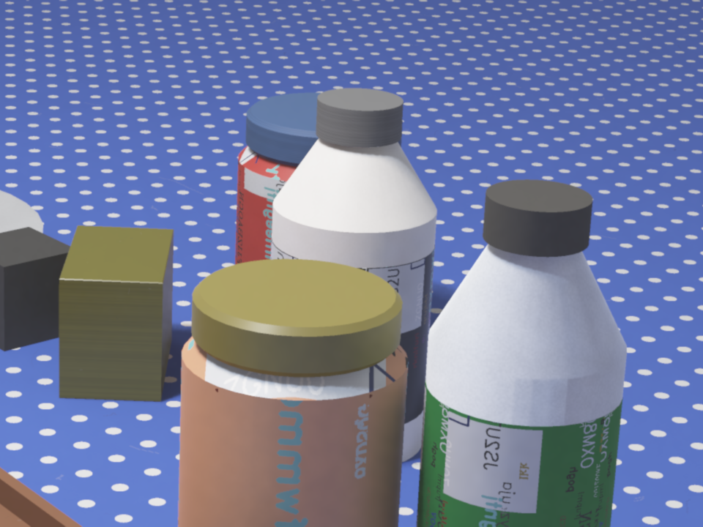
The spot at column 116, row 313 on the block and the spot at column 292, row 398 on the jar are 22 centimetres apart.
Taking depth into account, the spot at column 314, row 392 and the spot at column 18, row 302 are 28 centimetres apart.
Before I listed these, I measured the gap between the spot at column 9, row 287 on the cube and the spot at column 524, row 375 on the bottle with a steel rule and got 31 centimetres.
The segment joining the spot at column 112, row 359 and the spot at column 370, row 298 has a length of 21 centimetres.
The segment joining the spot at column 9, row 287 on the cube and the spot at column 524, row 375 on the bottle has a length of 31 centimetres.
